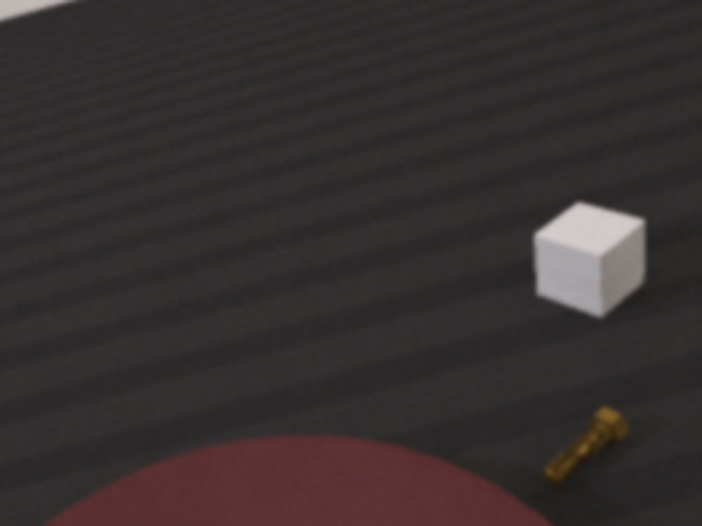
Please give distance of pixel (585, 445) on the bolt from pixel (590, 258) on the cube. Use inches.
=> 2.9 inches
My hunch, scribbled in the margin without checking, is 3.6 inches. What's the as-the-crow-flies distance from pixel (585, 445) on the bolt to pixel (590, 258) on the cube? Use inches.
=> 2.9 inches
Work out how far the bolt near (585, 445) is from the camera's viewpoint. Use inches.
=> 10.1 inches
